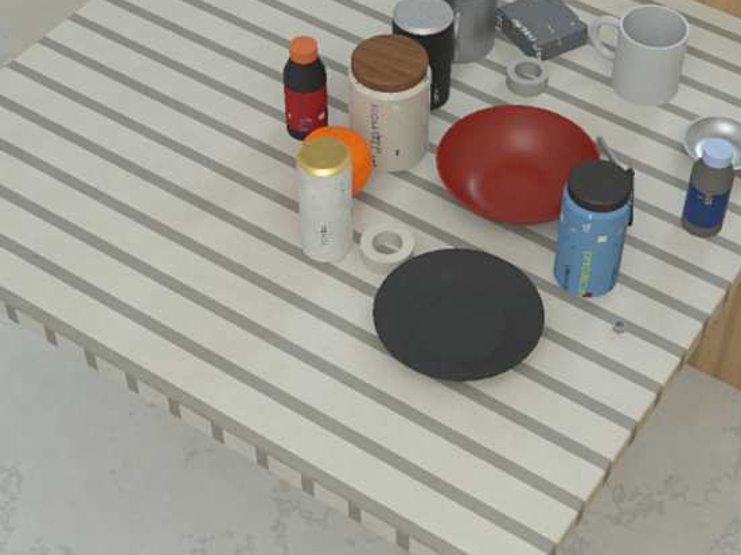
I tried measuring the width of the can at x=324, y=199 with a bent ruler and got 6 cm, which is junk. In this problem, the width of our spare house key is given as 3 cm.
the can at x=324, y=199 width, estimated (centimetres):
5
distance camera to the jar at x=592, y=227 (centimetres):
140
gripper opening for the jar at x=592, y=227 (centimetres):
6
